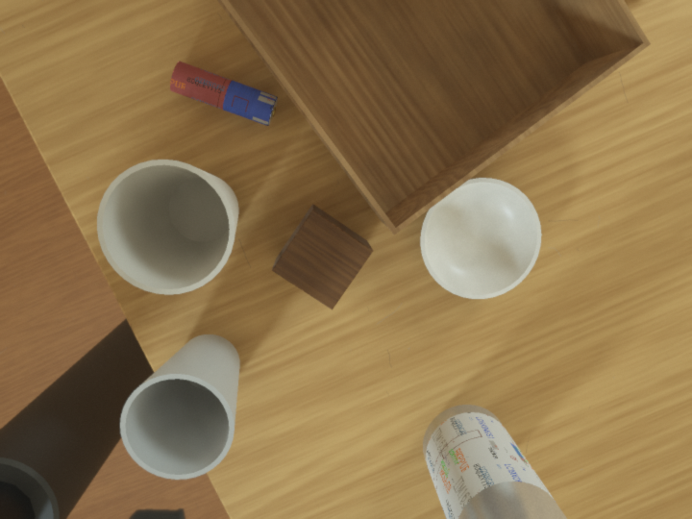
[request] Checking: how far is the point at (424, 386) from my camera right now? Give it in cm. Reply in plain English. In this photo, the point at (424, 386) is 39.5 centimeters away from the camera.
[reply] 39.5 centimeters, going by the figure you gave.
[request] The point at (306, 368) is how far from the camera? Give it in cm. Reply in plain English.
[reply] That's 38.9 centimeters.
